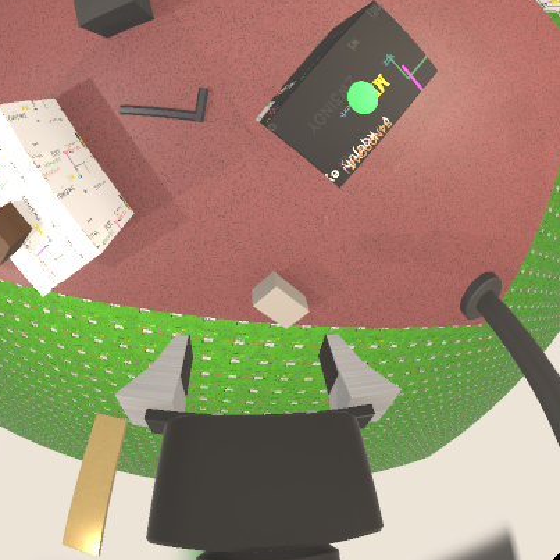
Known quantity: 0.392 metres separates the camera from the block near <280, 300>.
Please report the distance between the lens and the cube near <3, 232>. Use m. about 0.163 metres
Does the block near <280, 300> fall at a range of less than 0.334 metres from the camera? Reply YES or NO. NO
